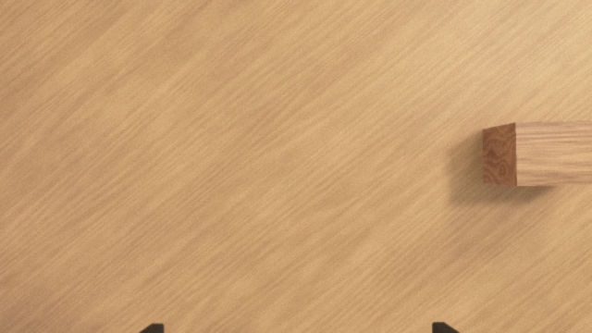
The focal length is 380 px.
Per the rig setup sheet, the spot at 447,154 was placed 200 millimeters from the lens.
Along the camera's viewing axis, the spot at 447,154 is 200 millimeters out.
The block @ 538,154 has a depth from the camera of 168 millimeters.
